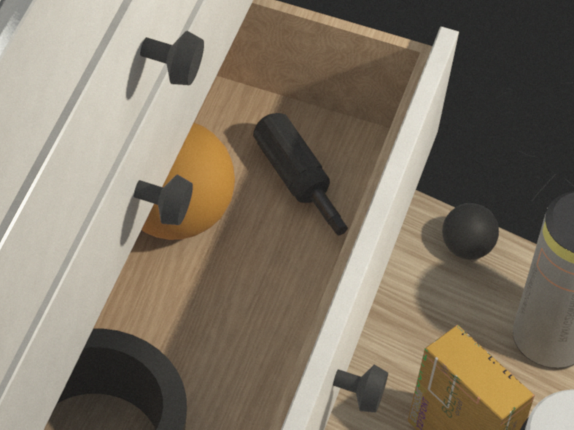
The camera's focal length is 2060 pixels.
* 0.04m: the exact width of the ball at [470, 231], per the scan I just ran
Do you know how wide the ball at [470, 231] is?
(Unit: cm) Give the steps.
Real size ≈ 4.0 cm, as given
No estimate is needed, so the answer is 4.0 cm.
